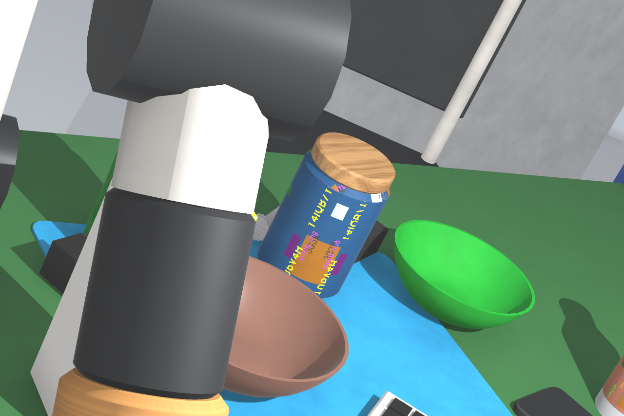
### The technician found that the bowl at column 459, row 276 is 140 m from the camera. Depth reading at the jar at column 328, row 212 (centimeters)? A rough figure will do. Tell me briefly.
Estimated at 122 cm.

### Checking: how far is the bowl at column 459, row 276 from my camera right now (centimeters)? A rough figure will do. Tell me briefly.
140 m can't be right. It looks like about 140 cm.

